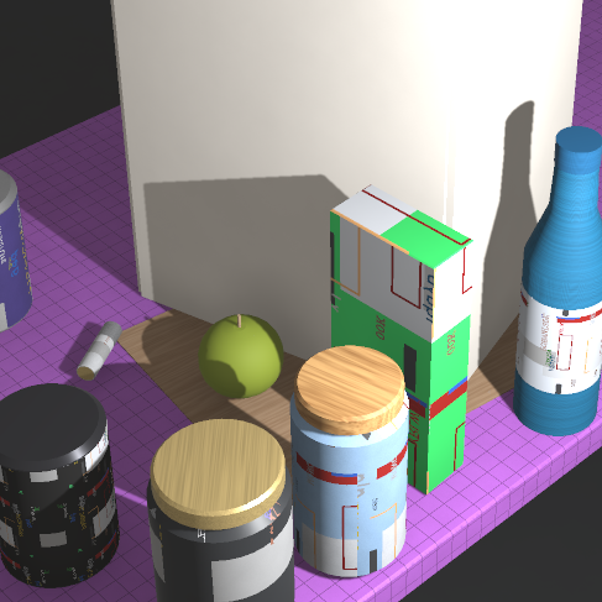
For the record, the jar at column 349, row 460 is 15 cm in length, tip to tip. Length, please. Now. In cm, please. 15 centimetres.
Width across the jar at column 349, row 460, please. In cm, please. 7 centimetres.
